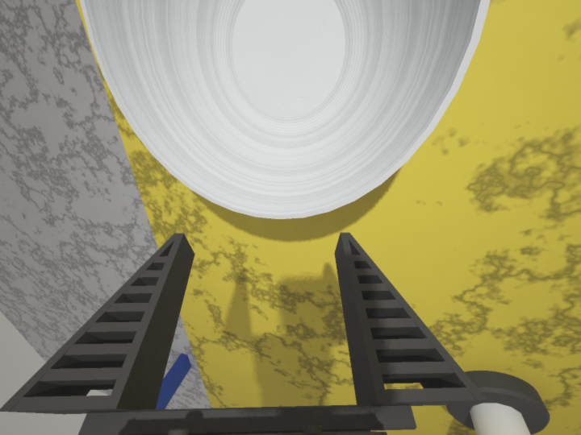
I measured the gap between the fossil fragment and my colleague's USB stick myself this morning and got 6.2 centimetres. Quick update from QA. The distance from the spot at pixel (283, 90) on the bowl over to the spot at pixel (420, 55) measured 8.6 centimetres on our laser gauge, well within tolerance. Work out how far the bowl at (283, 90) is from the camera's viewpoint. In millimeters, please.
167 mm.
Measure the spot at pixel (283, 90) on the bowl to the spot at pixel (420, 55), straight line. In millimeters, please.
86 mm.
